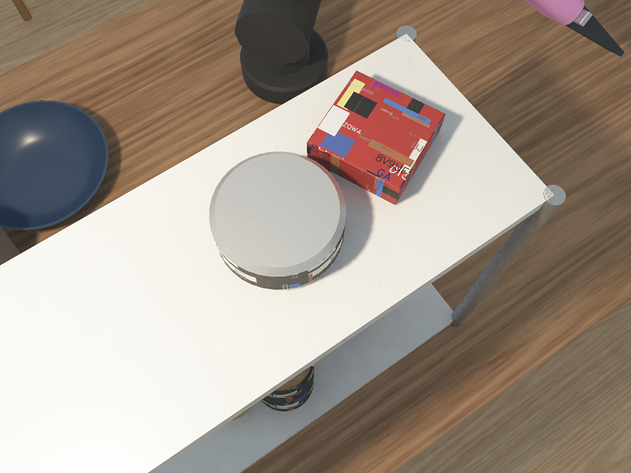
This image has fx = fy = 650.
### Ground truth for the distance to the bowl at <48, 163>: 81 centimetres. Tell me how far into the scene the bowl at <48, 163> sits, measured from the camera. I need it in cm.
Depth: 81 centimeters.

